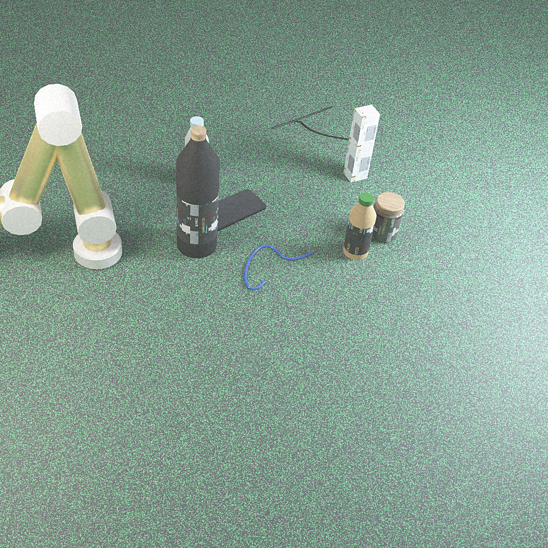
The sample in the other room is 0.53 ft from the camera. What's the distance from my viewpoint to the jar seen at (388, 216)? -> About 6.2 ft.
